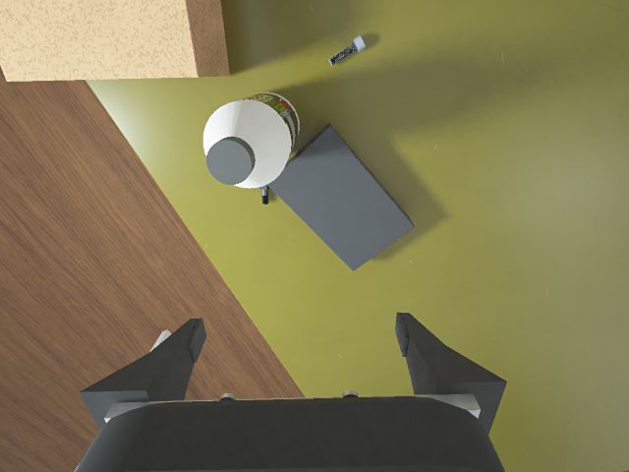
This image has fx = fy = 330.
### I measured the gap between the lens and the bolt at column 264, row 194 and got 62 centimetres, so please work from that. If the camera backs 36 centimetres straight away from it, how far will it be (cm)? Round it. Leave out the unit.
98

